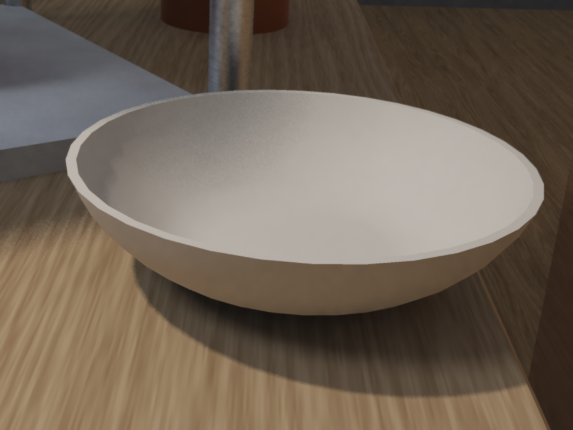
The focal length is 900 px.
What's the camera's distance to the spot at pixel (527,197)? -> 10.6 inches.
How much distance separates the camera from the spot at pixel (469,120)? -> 96 inches.
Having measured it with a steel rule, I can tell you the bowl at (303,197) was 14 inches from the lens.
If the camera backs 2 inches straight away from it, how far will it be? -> 16 inches.
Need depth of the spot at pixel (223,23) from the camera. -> 15.6 inches.
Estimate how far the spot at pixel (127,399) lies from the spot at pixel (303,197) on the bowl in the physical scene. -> 5.5 inches.
